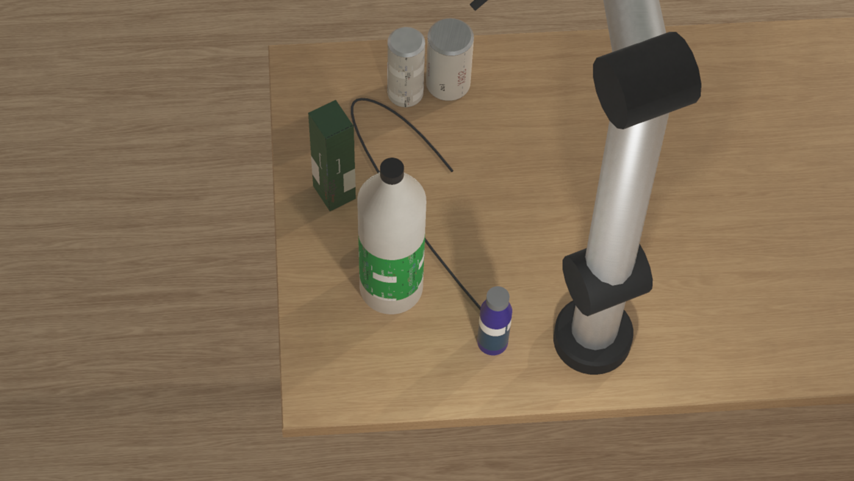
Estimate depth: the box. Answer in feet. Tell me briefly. It's about 7.8 ft away.
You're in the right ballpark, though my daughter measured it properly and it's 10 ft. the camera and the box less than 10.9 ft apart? Yes
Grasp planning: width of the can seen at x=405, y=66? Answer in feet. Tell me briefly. 0.2 ft
